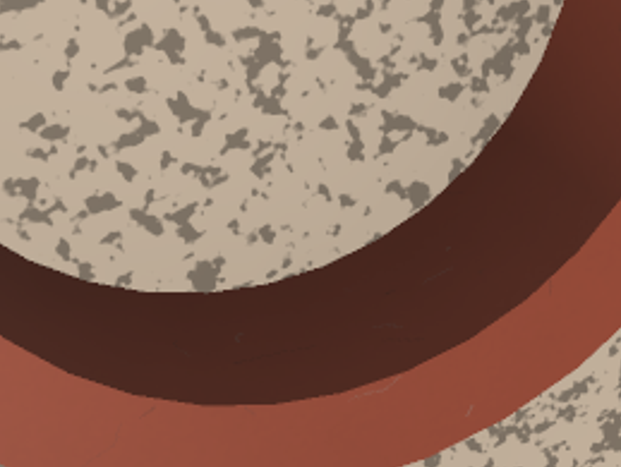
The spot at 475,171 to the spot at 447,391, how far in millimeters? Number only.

28

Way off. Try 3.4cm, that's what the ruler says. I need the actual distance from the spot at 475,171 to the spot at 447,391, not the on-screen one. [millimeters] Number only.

34

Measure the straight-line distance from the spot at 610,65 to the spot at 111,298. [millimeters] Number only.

66

